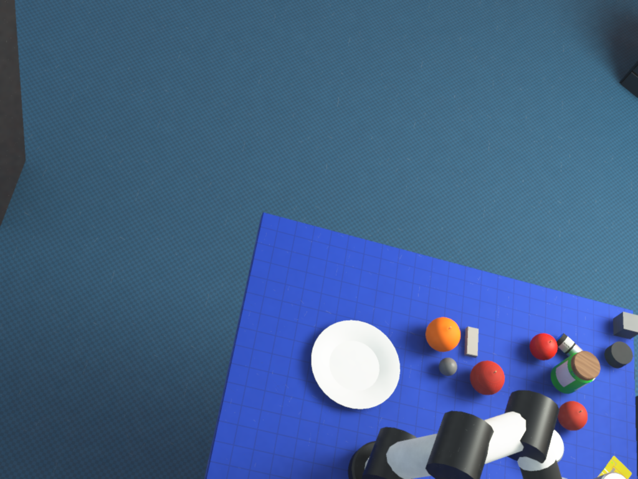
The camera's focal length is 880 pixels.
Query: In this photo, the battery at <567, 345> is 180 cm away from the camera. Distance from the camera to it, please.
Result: 180 cm
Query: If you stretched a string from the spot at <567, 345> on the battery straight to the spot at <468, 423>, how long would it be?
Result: roughly 54 cm
